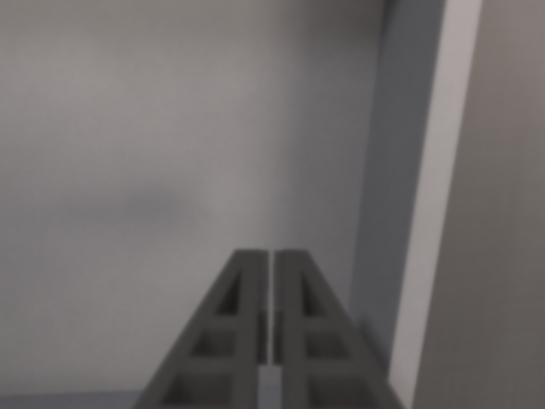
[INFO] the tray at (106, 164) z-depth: 0.133 m
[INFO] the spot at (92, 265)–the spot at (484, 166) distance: 0.087 m
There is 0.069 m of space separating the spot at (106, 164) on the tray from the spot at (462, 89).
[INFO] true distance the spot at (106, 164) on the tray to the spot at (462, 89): 0.069 m
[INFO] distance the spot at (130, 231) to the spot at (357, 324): 0.053 m
